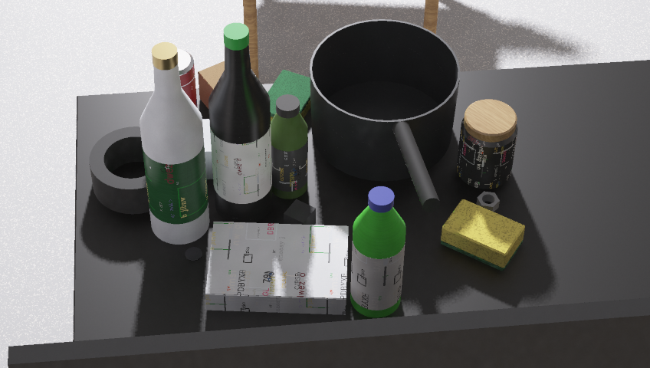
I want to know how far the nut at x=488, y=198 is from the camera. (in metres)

1.95 m

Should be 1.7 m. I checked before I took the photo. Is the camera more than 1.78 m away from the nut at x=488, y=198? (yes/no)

no

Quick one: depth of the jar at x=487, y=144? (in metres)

1.66 m

